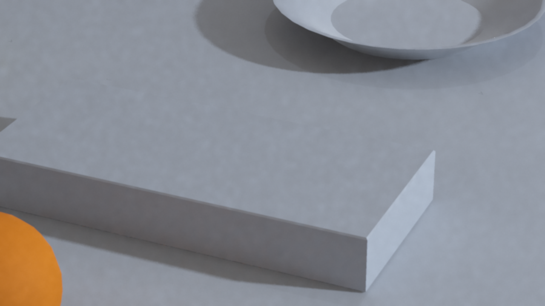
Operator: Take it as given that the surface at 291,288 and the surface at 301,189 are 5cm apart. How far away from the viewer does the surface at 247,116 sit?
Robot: Around 85cm.
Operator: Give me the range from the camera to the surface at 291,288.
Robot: Around 76cm.
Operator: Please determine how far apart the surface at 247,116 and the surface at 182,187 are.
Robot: Around 8cm.
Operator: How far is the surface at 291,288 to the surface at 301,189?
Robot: 5cm.
